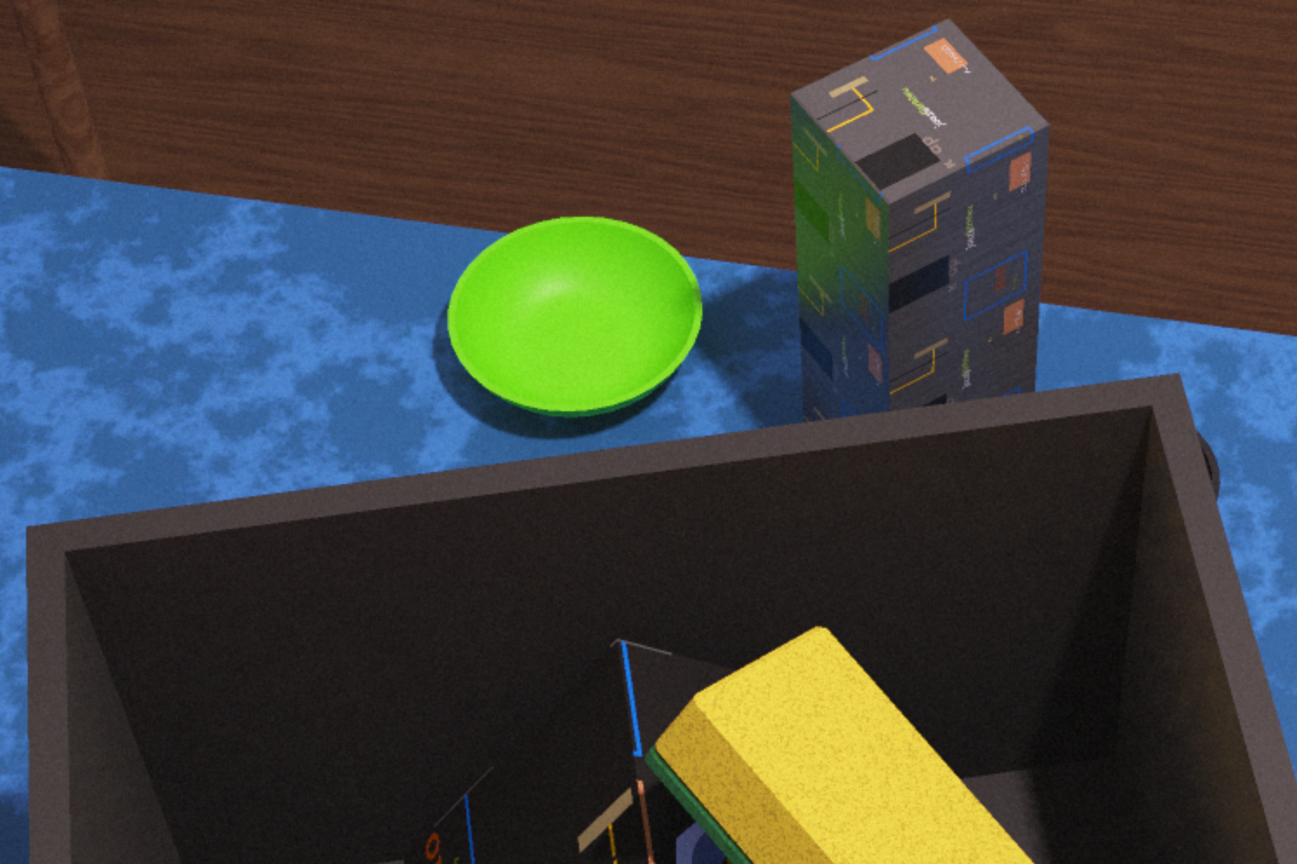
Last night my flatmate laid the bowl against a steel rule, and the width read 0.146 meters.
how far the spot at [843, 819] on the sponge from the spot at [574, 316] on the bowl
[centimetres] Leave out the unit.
60.7

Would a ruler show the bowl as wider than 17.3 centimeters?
nope

